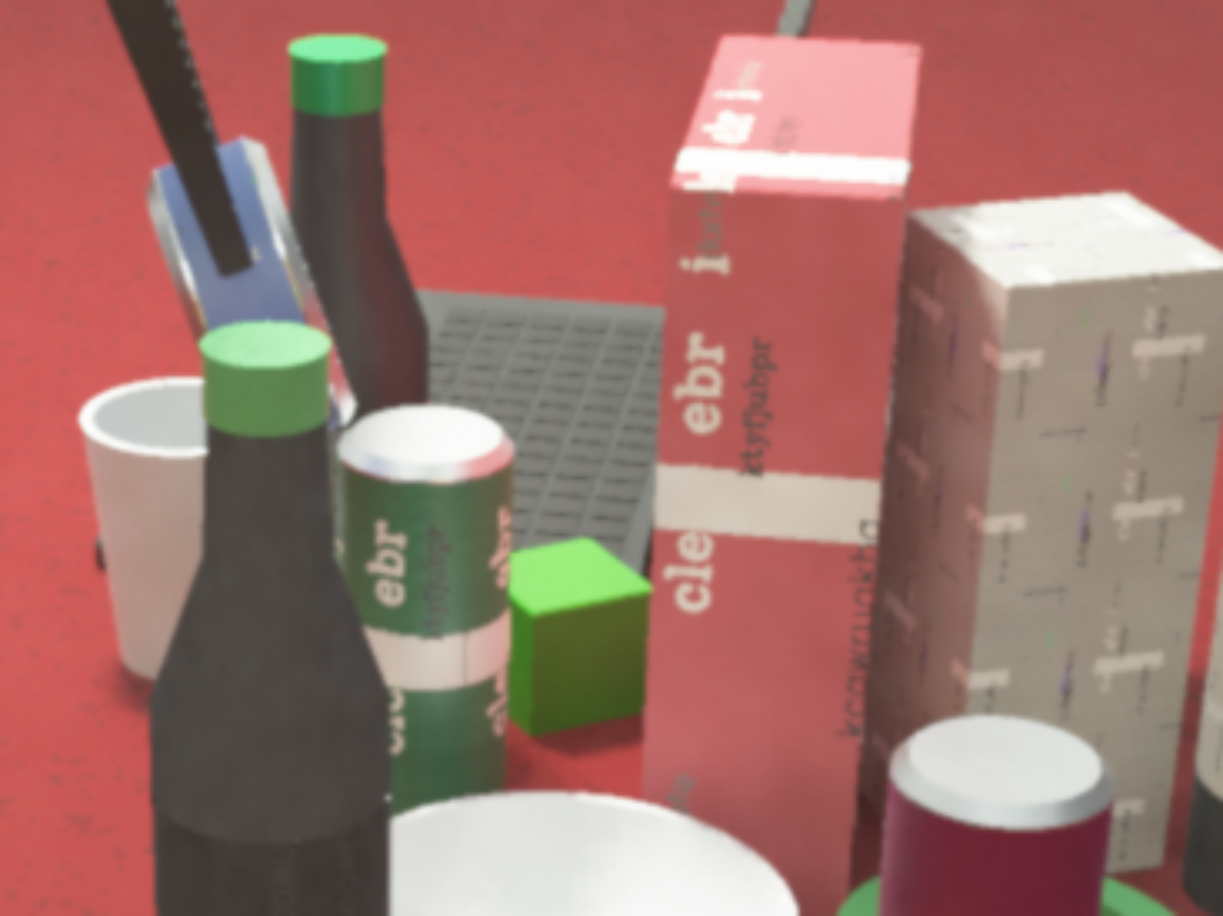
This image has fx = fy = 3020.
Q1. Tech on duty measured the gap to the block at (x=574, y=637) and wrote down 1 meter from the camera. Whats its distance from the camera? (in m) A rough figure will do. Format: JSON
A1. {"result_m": 1}

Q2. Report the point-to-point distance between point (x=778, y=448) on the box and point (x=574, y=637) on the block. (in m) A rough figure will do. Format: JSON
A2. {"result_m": 0.18}

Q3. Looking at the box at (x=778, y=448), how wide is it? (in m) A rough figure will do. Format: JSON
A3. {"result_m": 0.06}

